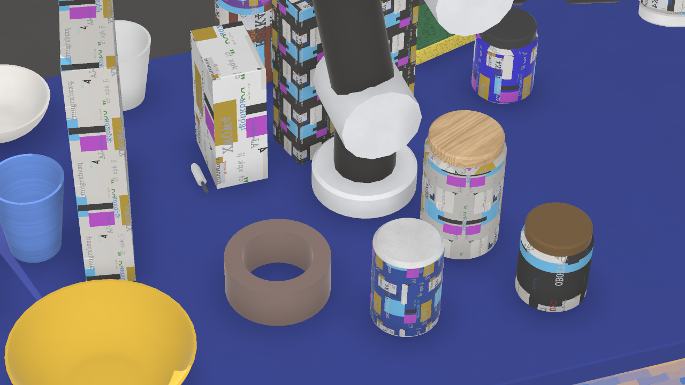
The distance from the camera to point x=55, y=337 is 180 cm.
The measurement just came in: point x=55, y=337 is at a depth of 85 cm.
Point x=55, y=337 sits 85 cm from the camera.
